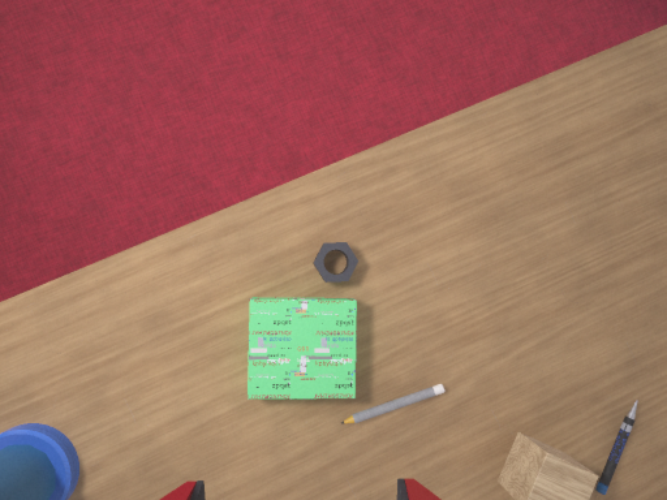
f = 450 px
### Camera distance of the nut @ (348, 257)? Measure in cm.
44.4

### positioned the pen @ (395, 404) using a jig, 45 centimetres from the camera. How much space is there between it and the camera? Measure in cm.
45

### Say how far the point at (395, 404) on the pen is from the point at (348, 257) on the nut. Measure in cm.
15.4

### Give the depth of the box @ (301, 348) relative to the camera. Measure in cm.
42.4

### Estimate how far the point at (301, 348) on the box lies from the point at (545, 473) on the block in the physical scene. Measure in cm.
25

